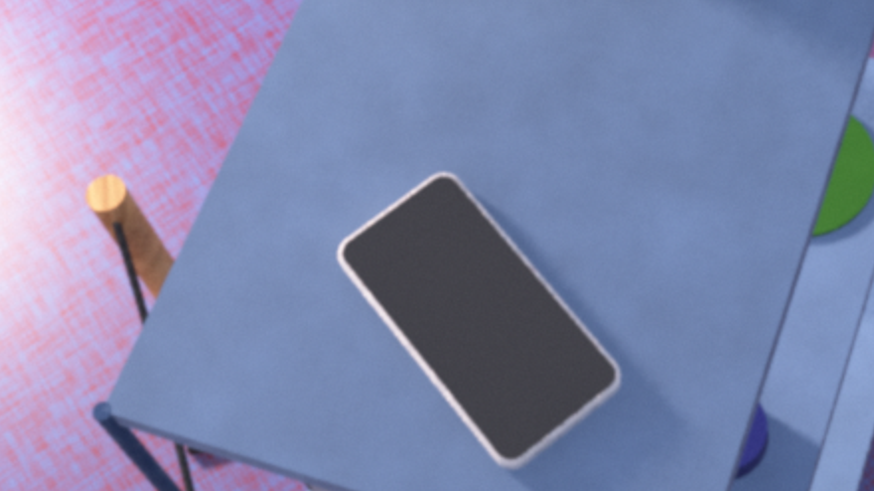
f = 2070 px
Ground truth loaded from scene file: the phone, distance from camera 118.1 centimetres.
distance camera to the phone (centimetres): 118.1
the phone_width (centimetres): 8.5
